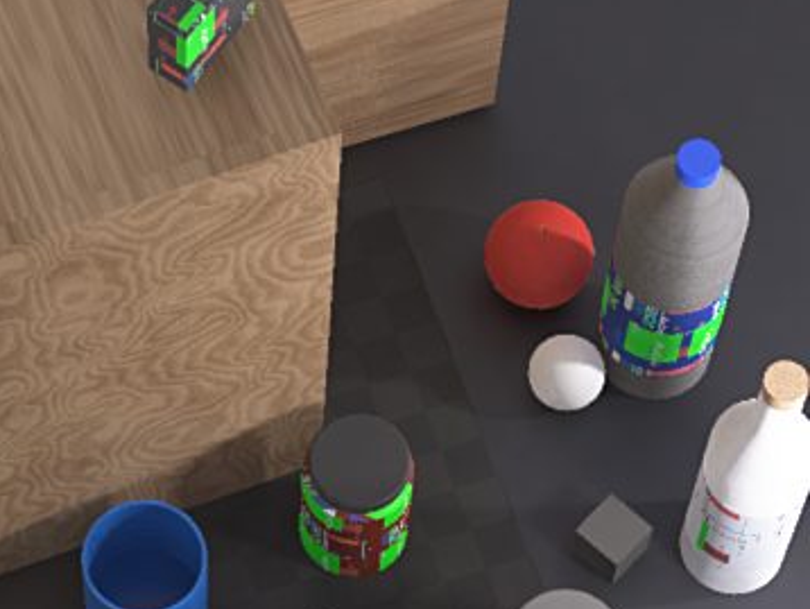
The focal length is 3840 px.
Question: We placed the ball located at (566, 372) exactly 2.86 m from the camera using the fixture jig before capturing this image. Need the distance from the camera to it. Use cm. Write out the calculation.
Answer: Depth = 286.0 cm (your figure)
No estimate is needed, so the answer is 286.0 cm.
